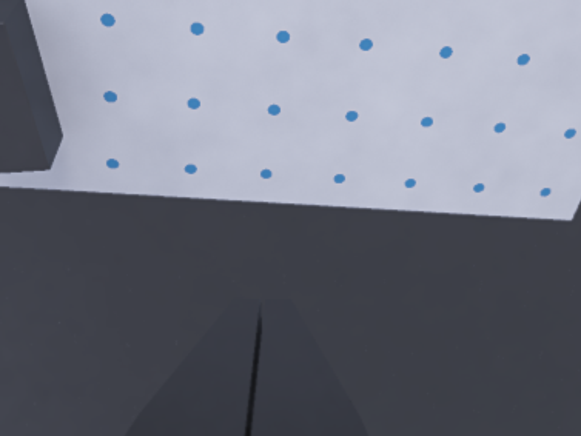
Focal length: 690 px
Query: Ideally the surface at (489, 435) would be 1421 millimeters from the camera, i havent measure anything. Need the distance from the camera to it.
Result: 1912 millimeters.
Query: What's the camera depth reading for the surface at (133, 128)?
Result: 427 millimeters.
